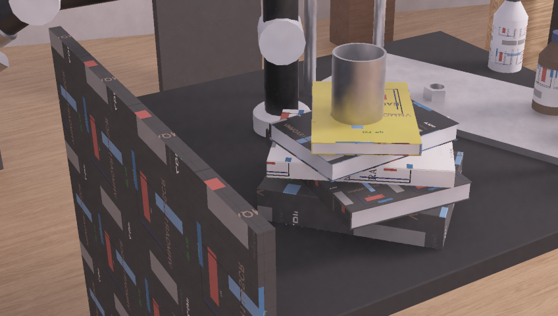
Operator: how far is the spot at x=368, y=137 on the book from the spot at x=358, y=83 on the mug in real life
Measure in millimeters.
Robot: Around 66 mm.
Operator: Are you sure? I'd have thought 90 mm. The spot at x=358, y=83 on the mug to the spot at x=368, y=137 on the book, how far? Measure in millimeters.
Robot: Around 66 mm.
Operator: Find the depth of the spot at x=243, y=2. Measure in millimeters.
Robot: Around 2772 mm.
